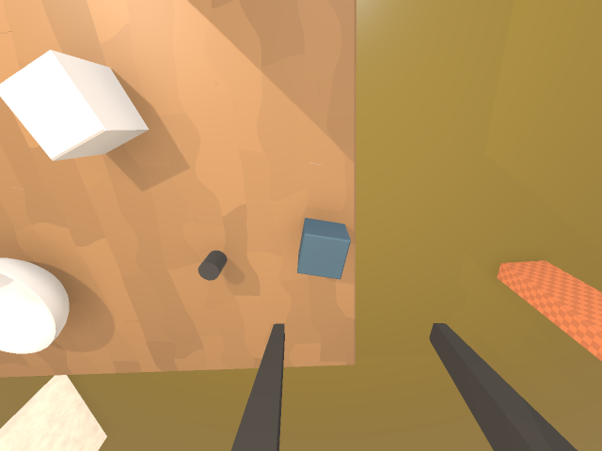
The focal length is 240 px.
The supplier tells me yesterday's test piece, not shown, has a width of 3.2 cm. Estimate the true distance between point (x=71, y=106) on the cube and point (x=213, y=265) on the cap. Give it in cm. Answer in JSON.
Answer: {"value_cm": 16.6}
